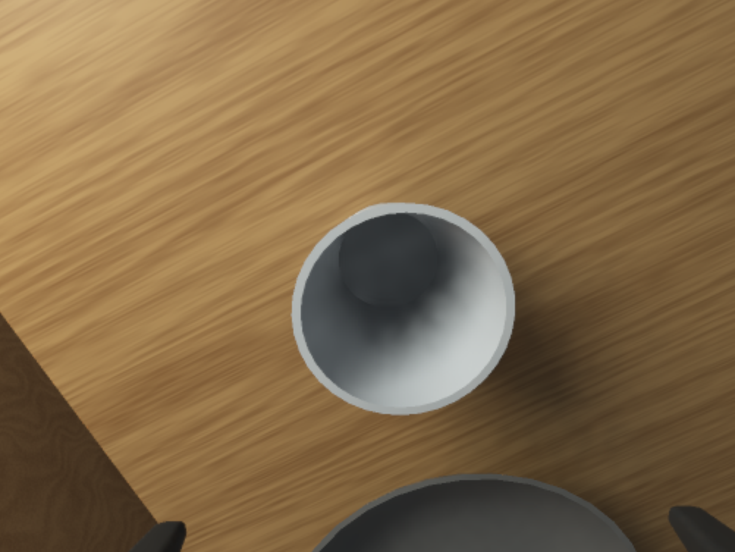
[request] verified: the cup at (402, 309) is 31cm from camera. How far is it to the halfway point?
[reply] 15.5cm.
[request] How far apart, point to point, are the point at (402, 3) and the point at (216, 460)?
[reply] About 28.8cm.
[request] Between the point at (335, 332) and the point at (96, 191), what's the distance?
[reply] About 15.6cm.
